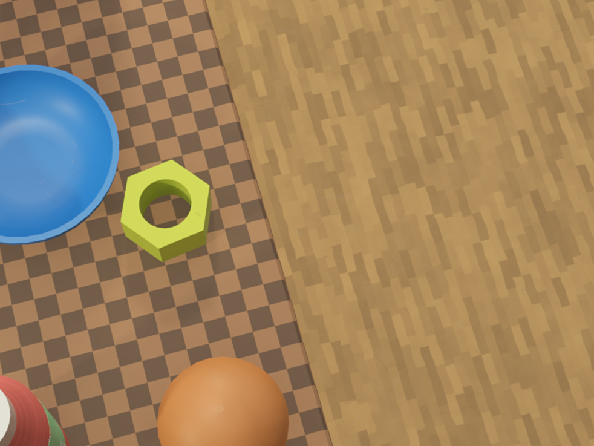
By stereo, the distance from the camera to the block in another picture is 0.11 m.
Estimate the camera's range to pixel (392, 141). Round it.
The camera is 1.37 m from pixel (392, 141).
